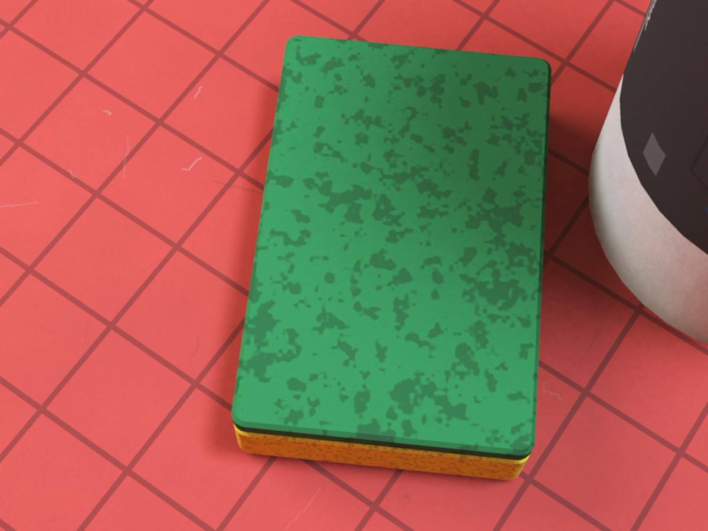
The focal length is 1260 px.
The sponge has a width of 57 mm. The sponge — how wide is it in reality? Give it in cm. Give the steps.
Actual size = 5.7 cm (your figure)
There's nothing to calculate: the width is 5.7 cm.
